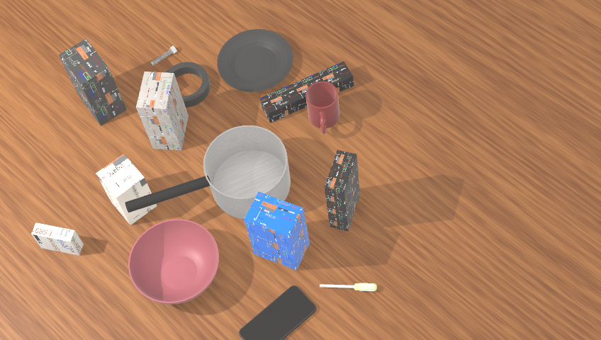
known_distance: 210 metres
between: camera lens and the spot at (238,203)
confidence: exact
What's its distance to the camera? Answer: It looks closer to 2.06 metres, so I'd double-check that 210 metres.
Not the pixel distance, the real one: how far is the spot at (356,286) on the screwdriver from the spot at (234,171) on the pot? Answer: approx. 0.37 metres
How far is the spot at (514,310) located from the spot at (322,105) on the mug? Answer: approx. 0.6 metres
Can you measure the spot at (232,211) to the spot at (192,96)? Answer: approx. 0.3 metres
